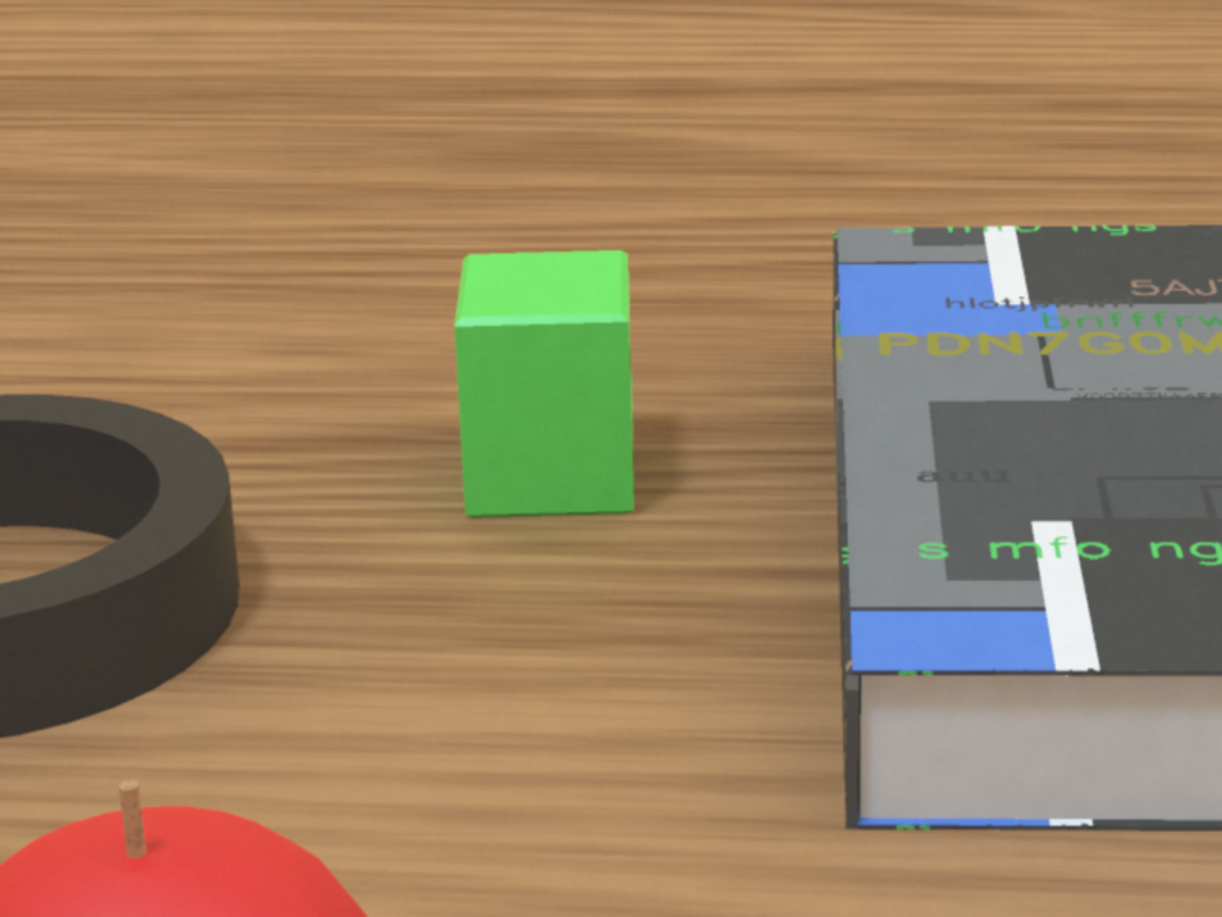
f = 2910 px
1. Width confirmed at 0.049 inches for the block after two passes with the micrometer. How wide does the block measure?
About 1.4 inches, going by the photo. Is 0.049 inches a typo?
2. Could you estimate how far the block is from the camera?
about 22.9 inches
